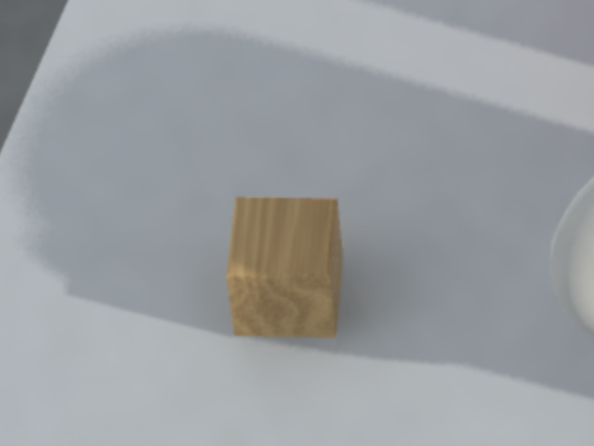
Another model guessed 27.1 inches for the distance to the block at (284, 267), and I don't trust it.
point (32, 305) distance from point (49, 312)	0.2 inches
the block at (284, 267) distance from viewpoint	31.7 inches
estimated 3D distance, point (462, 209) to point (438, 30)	2.3 inches
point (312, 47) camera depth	34.6 inches
